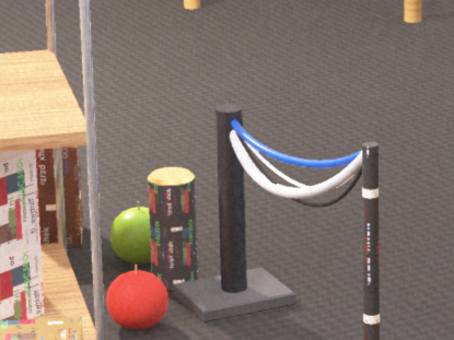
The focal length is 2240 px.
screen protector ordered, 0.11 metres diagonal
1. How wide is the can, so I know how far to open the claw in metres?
0.05 metres or so.
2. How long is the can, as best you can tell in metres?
0.13 metres, roughly.
